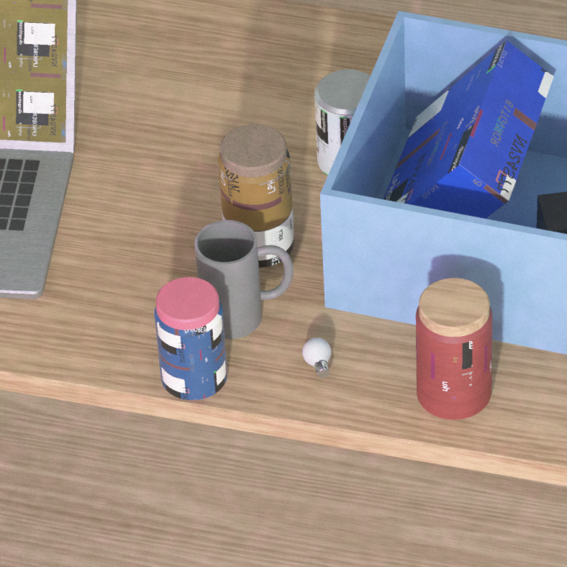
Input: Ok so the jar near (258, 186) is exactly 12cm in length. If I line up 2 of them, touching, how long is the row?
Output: It works out to 24cm.
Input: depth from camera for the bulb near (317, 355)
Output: It's 278cm away.
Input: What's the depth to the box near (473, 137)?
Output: 279cm.
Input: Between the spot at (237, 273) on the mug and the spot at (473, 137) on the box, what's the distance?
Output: 25cm
